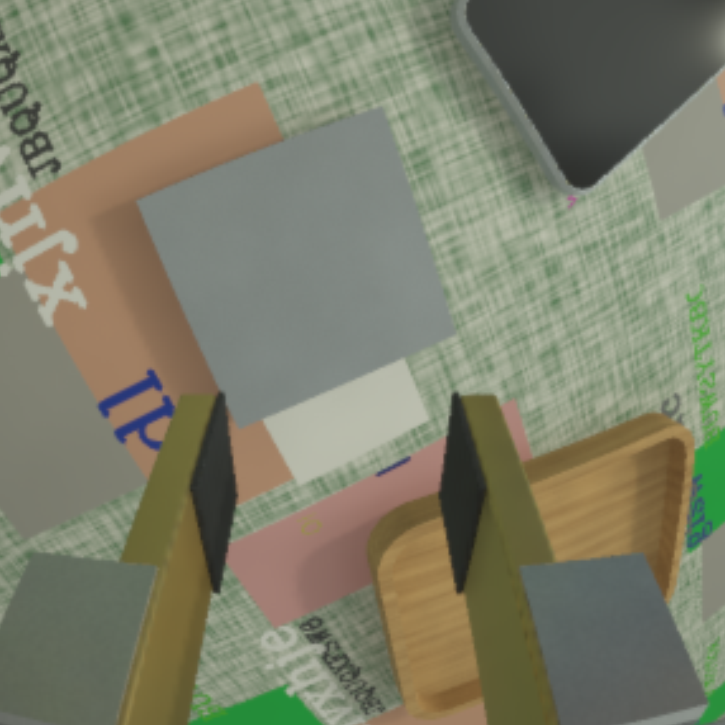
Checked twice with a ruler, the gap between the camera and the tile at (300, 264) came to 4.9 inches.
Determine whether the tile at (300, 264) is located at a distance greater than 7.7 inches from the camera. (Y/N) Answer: N
